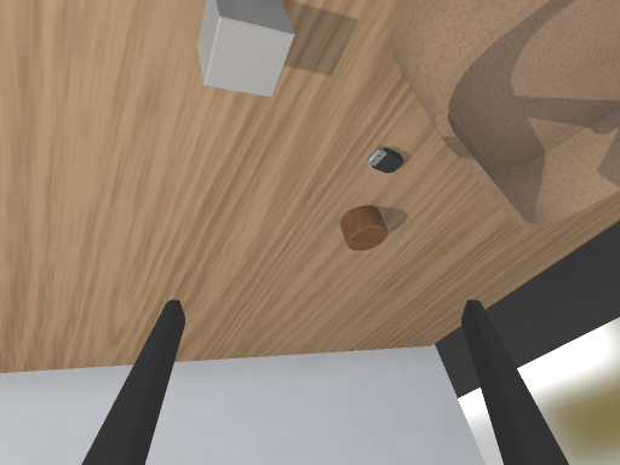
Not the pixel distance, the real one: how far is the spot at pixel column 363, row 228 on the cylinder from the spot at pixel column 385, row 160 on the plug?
6.9 cm
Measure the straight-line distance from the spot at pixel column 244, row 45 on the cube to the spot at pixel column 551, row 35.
21.1 cm
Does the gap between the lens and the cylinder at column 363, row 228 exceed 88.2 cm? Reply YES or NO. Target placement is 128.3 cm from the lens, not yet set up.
NO
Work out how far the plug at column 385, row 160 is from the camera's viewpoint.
33.5 cm
